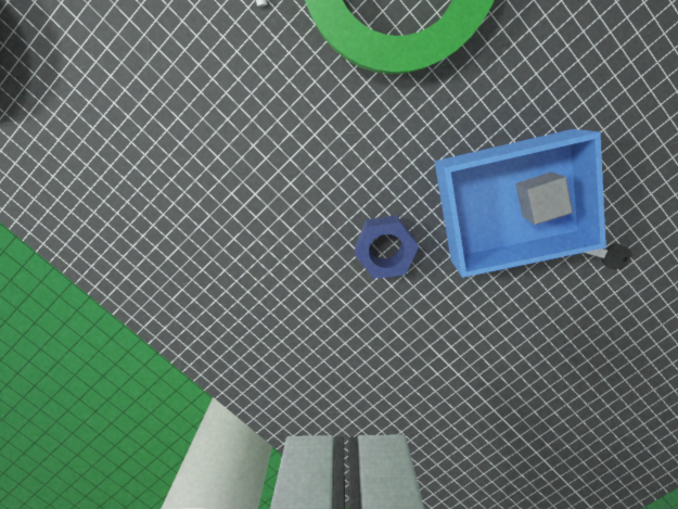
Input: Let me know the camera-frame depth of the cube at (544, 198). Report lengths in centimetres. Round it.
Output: 28 centimetres.
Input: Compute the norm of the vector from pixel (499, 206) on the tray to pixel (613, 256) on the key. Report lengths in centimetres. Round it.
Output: 9 centimetres.
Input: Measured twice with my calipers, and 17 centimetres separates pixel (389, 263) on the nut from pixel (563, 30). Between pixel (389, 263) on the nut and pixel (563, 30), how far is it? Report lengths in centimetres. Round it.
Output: 17 centimetres.
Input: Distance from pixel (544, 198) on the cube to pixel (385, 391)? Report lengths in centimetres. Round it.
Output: 18 centimetres.
